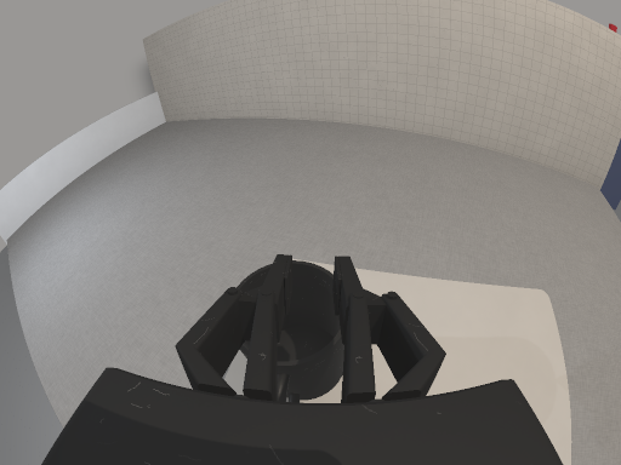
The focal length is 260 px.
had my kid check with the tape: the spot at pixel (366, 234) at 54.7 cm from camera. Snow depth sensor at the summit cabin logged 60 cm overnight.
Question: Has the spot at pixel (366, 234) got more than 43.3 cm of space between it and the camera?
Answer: Yes

